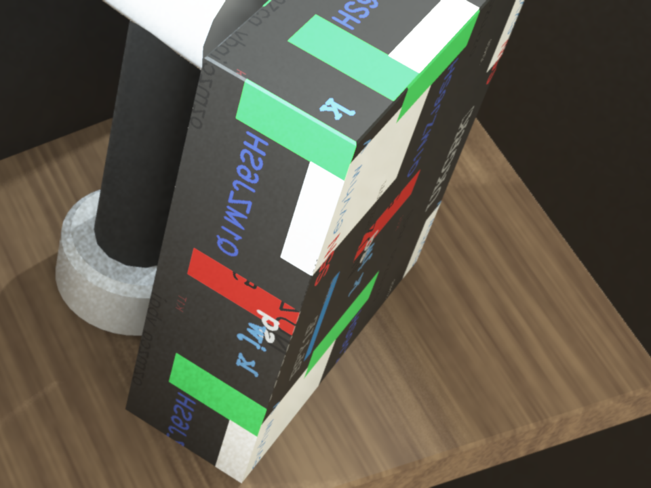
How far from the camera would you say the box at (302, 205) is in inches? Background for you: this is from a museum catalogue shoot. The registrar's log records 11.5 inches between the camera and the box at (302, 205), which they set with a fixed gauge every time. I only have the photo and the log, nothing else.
11.5 inches

